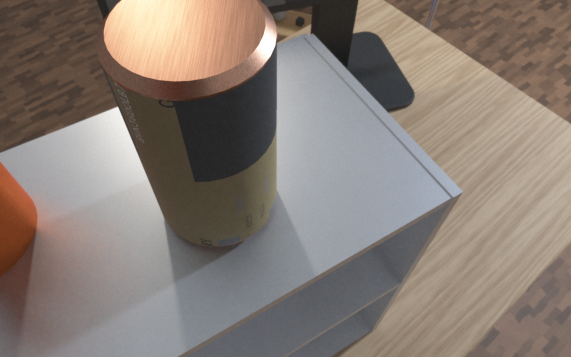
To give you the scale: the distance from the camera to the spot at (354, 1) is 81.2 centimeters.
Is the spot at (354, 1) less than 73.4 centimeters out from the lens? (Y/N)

N

